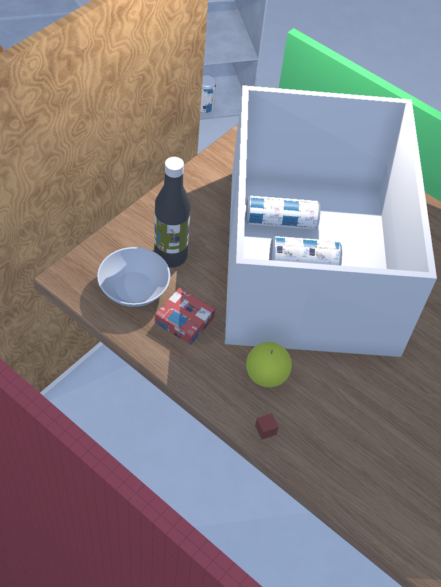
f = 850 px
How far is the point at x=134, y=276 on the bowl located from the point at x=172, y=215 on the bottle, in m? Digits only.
0.15
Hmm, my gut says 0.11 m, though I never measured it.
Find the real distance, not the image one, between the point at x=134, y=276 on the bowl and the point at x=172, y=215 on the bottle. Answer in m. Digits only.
0.15
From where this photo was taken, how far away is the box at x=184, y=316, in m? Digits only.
1.43
